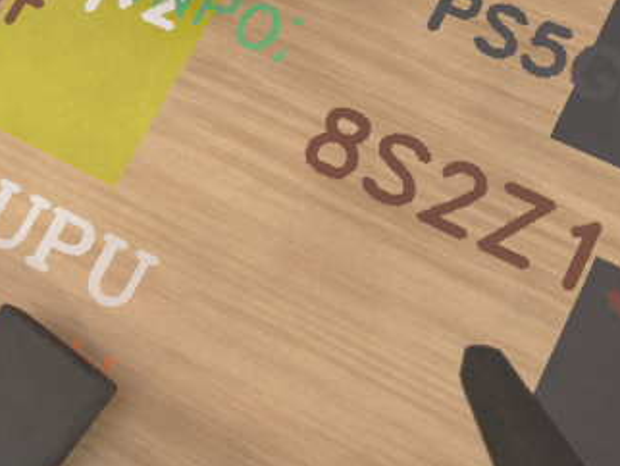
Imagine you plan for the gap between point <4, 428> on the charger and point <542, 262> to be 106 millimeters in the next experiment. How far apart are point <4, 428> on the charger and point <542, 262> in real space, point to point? 128 millimeters
